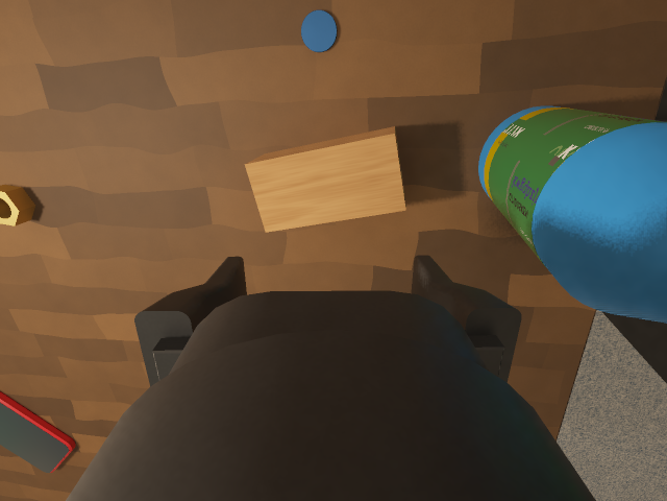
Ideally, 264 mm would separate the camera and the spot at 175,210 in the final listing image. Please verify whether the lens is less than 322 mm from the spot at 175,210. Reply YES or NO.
YES
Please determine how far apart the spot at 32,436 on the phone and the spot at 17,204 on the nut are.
279 mm
